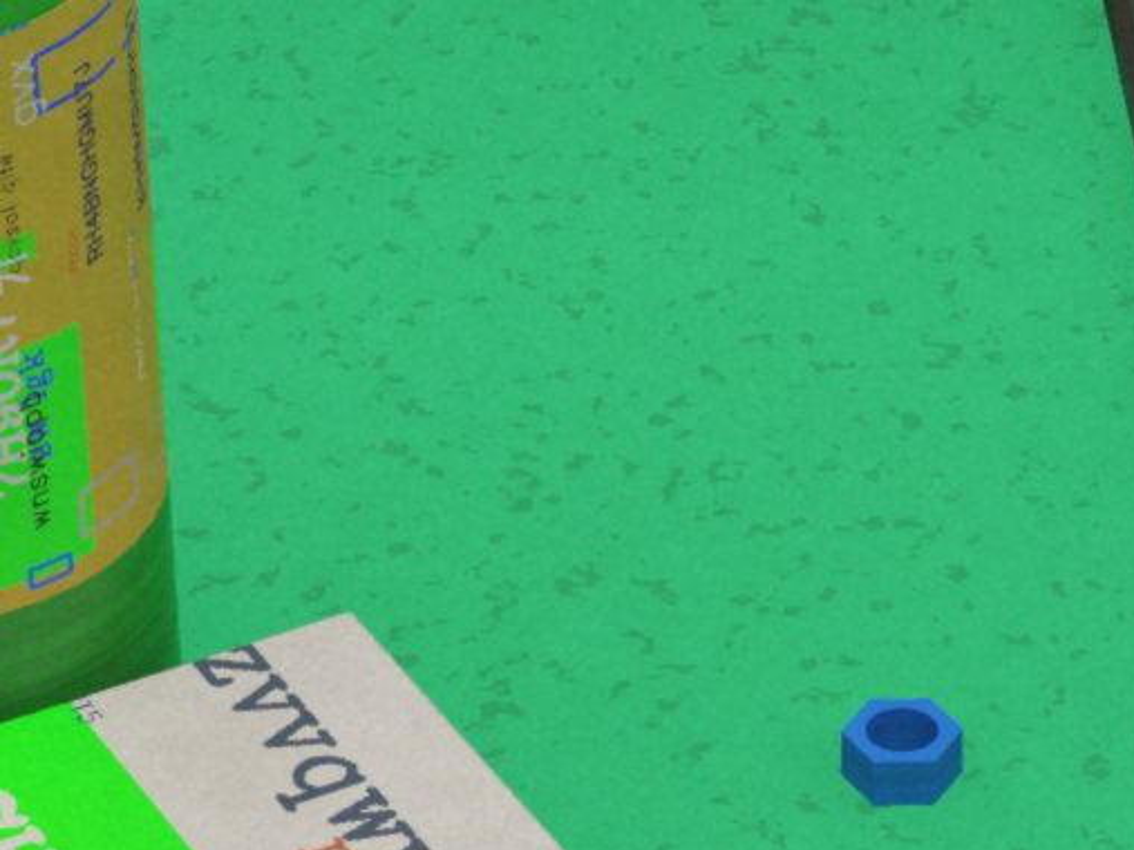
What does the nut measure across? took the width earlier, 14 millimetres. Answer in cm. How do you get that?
True span ≈ 1.4 cm (given)
So the width is 1.4 cm.
